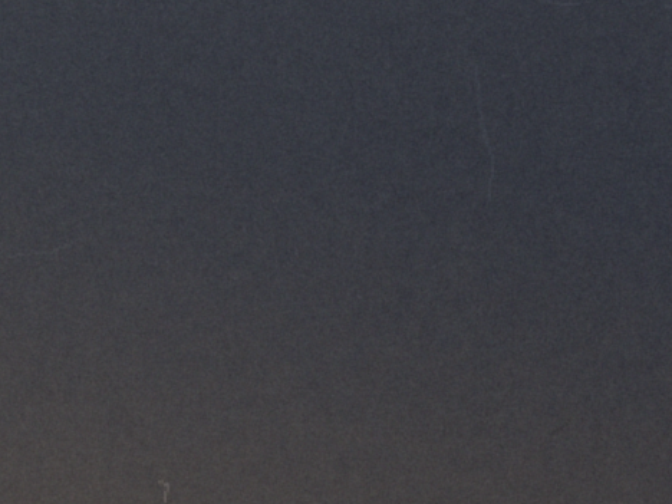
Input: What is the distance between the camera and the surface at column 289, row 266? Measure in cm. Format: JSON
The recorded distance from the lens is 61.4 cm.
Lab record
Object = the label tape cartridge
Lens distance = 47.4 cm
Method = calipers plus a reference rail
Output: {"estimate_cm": 61.4}
